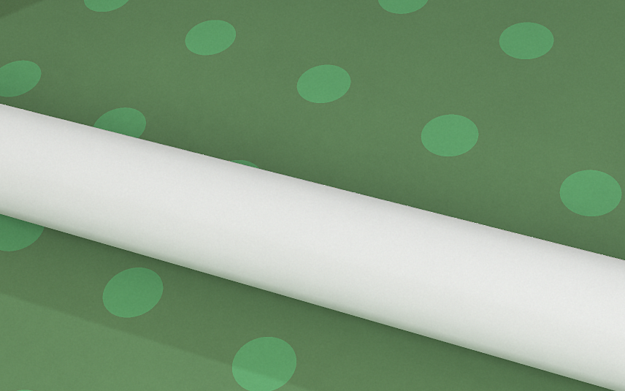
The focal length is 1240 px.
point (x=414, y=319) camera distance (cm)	24
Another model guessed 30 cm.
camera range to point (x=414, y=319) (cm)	24
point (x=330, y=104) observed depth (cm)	31
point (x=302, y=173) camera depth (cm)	29
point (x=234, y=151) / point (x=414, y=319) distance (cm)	8
